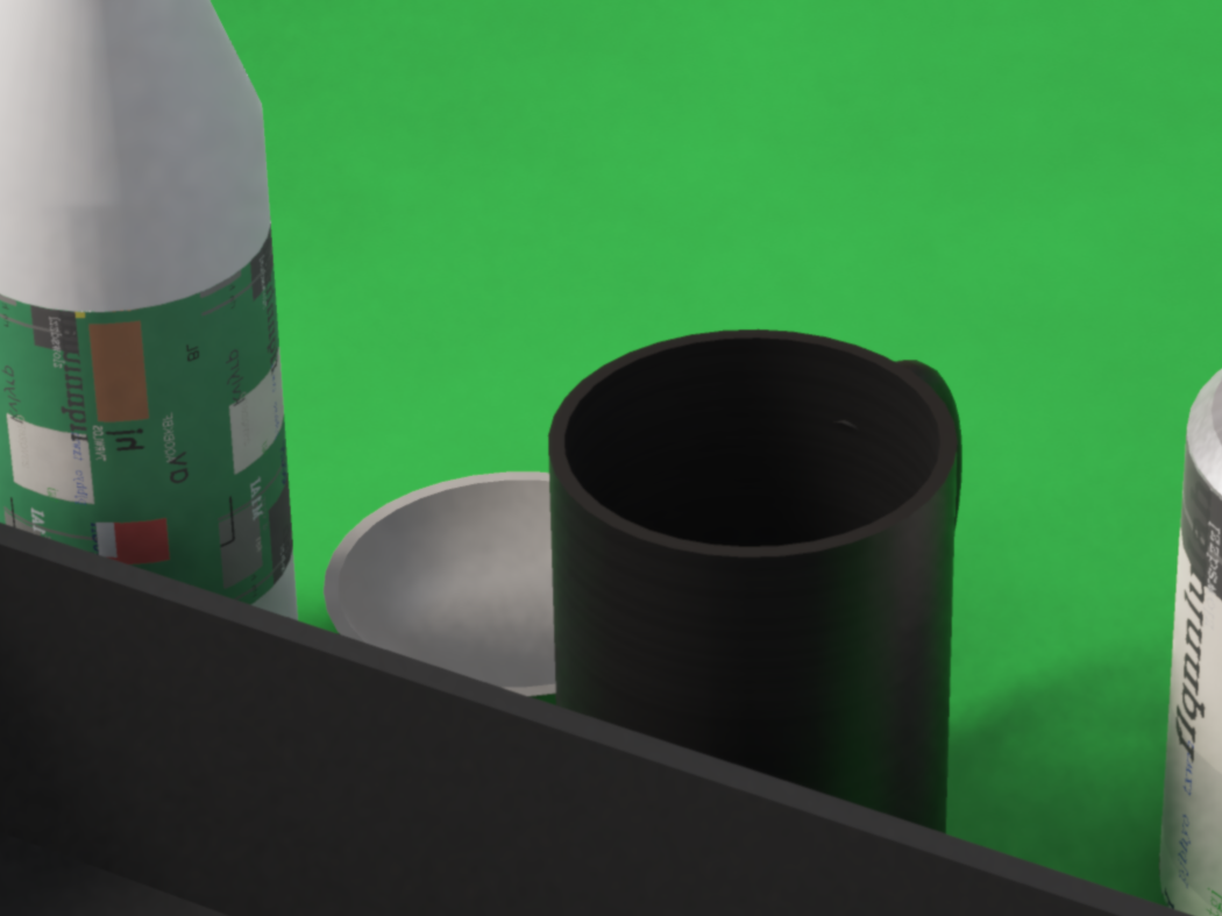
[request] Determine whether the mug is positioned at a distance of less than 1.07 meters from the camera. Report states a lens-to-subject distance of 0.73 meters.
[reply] Yes.
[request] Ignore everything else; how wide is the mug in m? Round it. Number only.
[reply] 0.07
